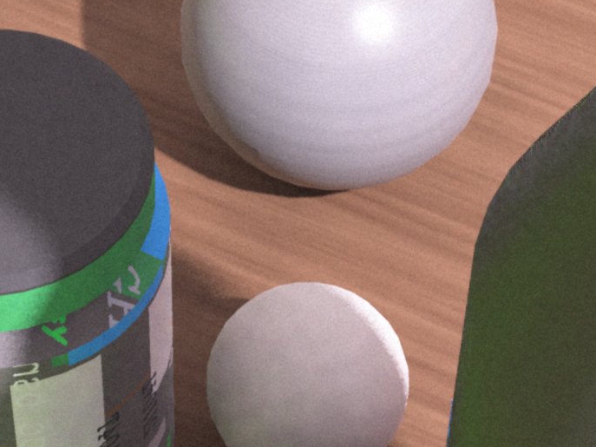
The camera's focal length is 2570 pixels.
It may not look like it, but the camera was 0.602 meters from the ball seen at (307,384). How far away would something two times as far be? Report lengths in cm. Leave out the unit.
120.4
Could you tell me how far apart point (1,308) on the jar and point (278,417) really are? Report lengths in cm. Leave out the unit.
10.7
